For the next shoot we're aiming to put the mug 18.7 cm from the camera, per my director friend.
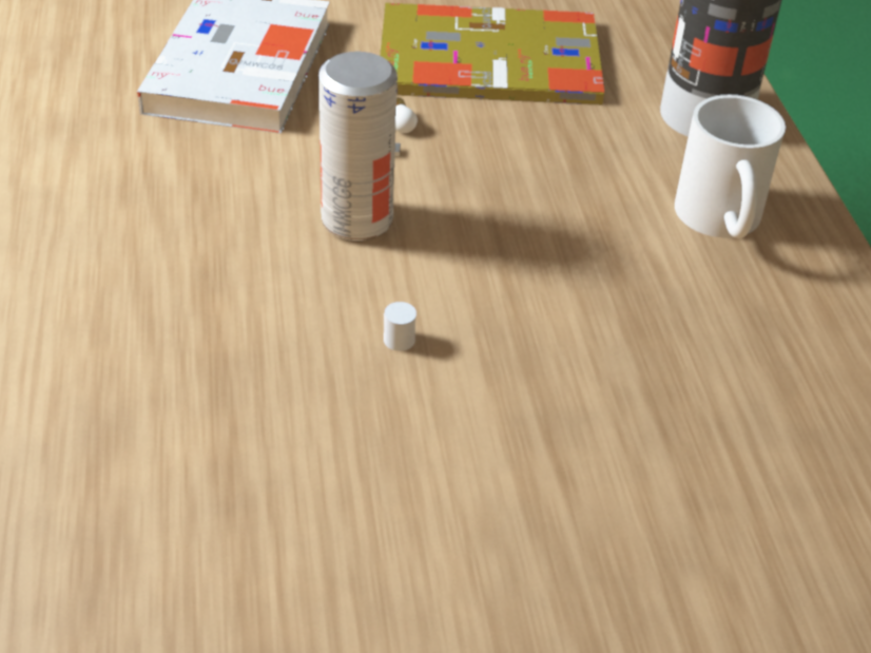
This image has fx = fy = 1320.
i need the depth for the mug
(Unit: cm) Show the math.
True size ≈ 6.4 cm
Edges: (684, 155), (771, 177)
Size in pixels = √((771 - 684)² + (177 - 155)²) = 90 px
Distance from the camera = focal length × true size / size in pixels = 1320 × 6.4 / 90 = 93.9 cm
